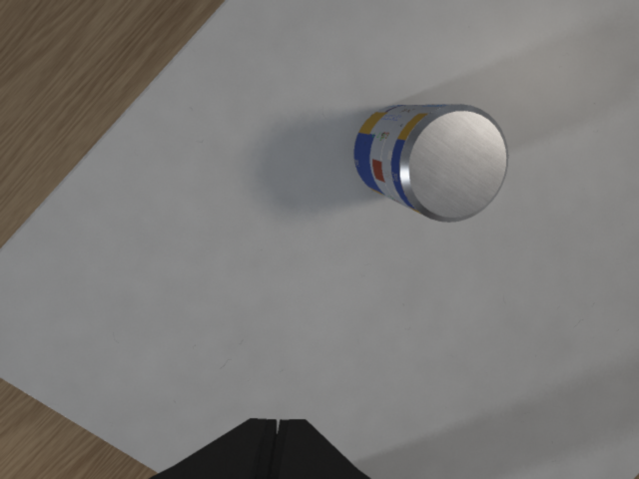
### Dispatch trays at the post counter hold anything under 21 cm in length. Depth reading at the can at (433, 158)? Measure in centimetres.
31 cm

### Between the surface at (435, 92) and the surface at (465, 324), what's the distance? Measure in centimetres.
21 cm

